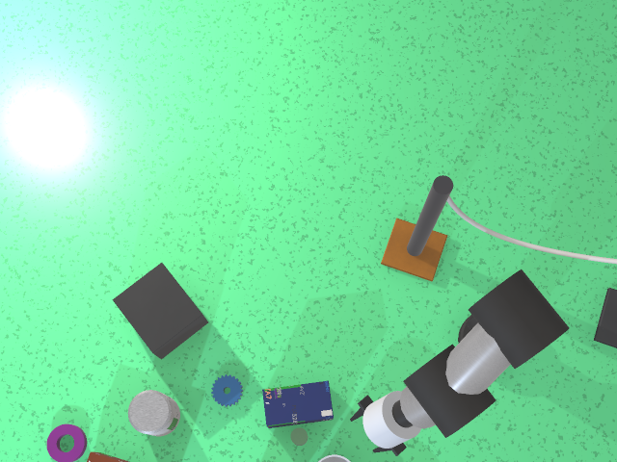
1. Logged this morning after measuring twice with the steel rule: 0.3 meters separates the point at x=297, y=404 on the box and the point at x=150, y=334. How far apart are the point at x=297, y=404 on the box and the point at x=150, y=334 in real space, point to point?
0.3 meters
